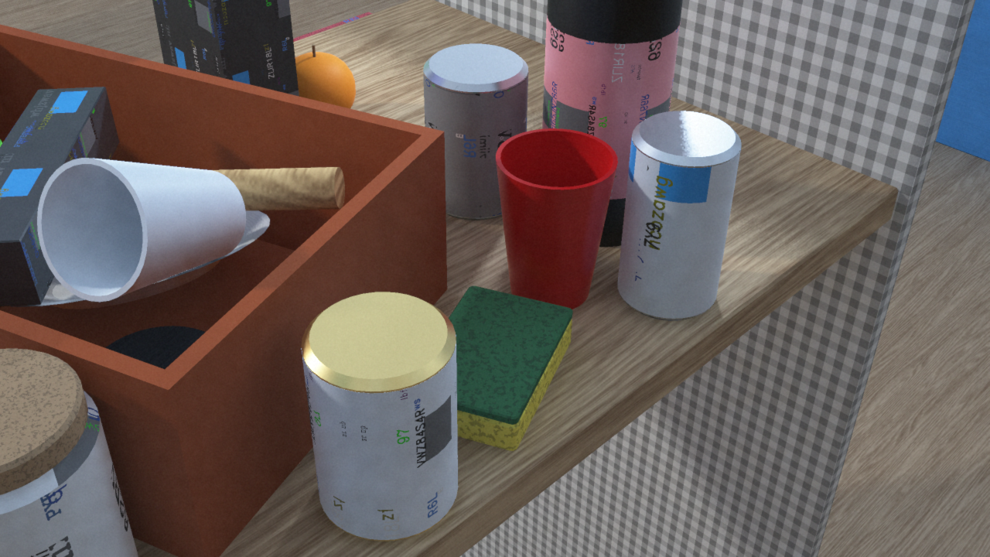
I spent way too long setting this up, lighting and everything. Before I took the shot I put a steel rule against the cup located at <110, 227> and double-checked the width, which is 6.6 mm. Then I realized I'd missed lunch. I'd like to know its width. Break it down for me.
6.6 mm can't be right, so I'll go by the picture.
Depth ≈ 54.4 cm
Edge pixels: (134, 290), (147, 164)
Size in pixels = sqrt((147 - 134)^2 + (290 - 164)^2) = 127 px
Focal length ≈ 1090 px
True size = depth * size in pixels / focal length = 54.4 * 127 / 1090 = 6.3 cm
